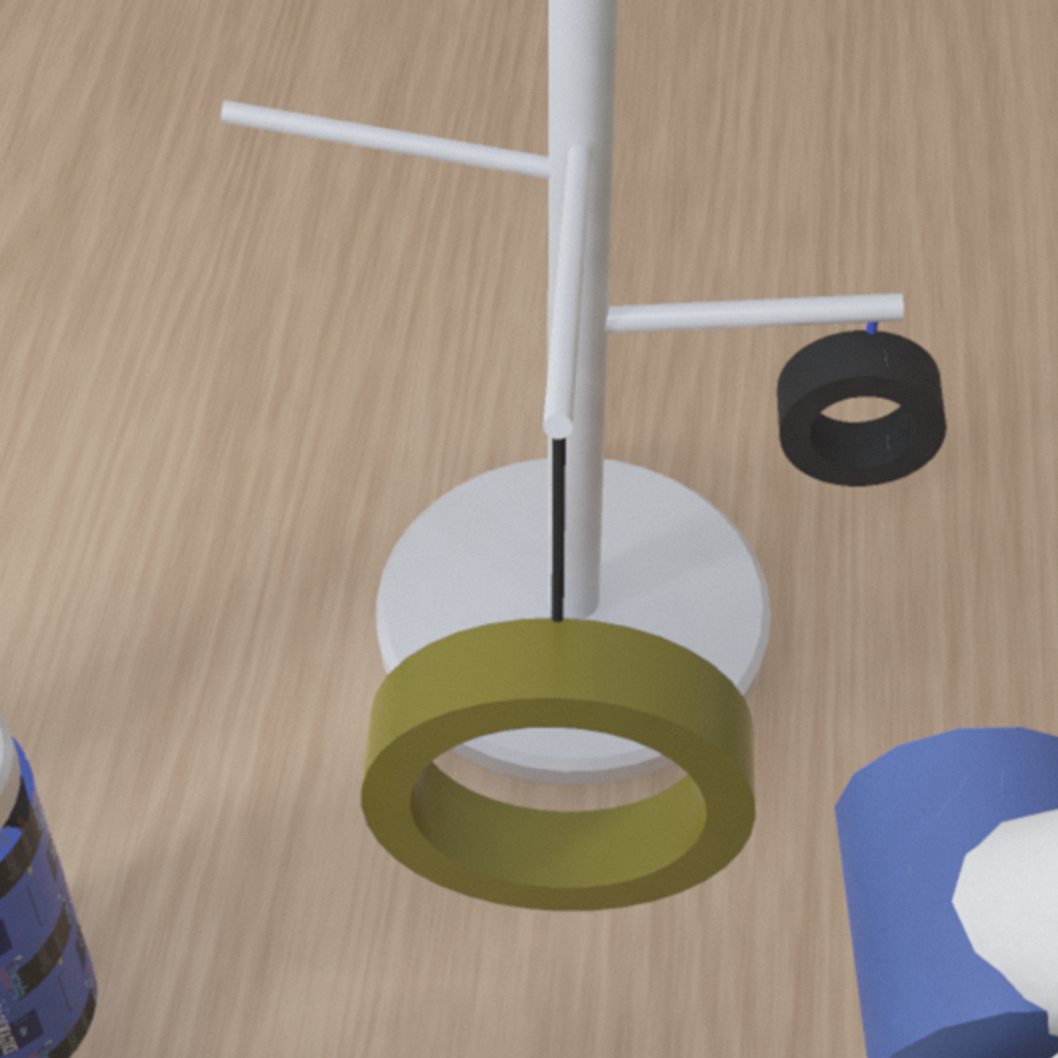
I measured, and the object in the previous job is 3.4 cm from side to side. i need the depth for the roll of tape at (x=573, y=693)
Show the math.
Actual size ≈ 9.7 cm
Endpoints: (365, 764), (754, 764)
Size in the image = 754 − 365 = 389 px
Focal length ≈ 2210 px
Distance = focal length × actual size / size in the image = 2210 × 9.7 / 389 = 55.1 cm
